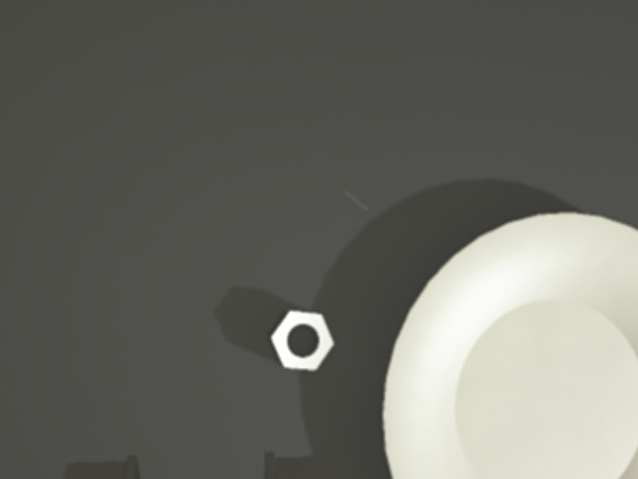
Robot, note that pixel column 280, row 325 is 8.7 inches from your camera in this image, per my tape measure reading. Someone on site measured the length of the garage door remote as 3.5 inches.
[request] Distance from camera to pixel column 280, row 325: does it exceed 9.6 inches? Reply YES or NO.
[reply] NO
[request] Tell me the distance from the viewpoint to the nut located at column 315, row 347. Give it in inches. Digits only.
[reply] 8.9
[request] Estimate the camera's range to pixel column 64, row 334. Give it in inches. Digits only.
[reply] 8.3
